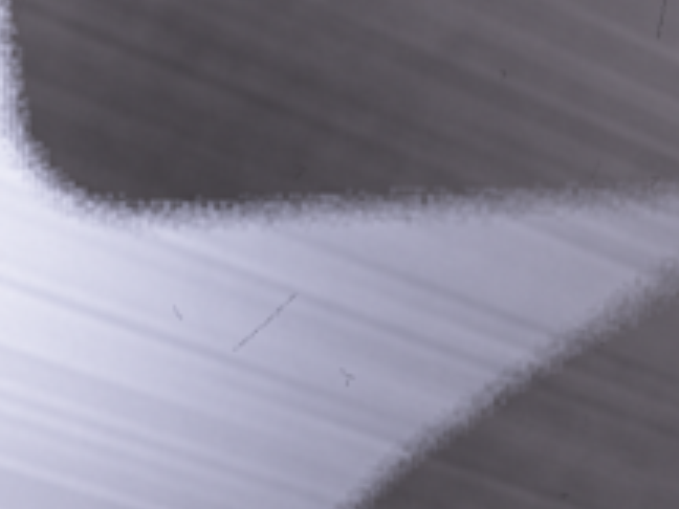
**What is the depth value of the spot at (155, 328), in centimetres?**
Approx. 5.6 cm.

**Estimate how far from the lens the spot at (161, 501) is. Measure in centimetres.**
Approx. 5.7 cm.

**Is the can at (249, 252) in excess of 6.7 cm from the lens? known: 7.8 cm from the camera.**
Yes.

